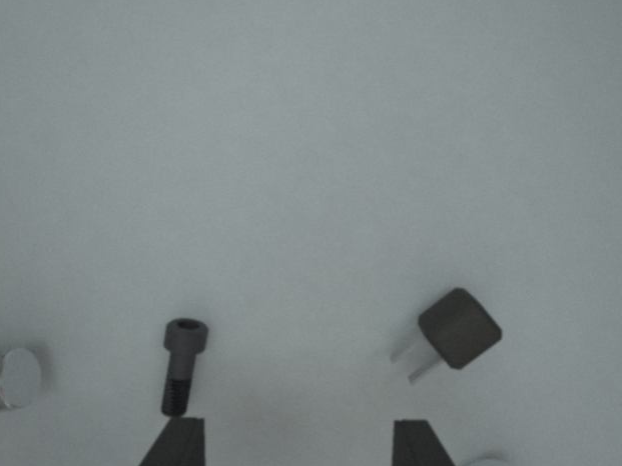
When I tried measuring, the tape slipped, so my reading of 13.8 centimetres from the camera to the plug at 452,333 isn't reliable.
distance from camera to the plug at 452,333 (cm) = 18.1
